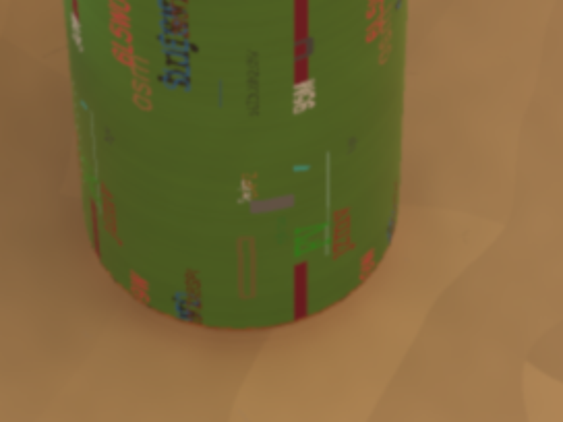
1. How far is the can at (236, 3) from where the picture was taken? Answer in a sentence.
The can at (236, 3) sits about 0.528 meters away.
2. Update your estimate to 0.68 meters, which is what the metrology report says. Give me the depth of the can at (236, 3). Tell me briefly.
0.68 meters, as you mentioned.
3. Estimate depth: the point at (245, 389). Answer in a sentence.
That's 0.781 meters.
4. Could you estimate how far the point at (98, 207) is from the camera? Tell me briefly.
Depth: 0.776 meters.
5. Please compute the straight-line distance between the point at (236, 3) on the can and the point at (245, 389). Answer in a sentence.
It comes to 0.137 meters.
